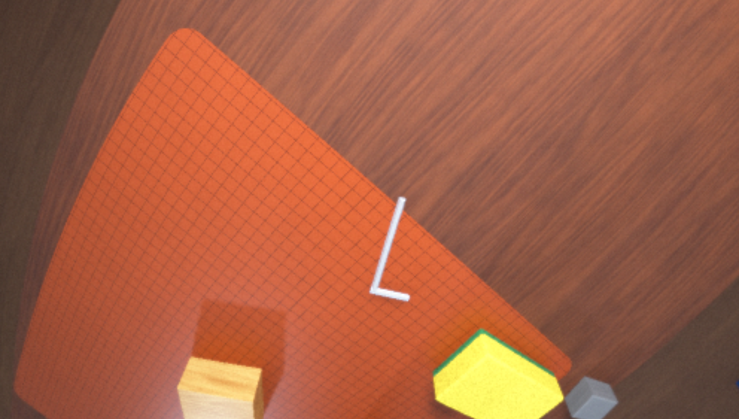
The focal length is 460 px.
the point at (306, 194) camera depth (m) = 0.302
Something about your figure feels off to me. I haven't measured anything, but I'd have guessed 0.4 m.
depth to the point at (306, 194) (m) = 0.302
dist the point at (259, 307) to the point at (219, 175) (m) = 0.108
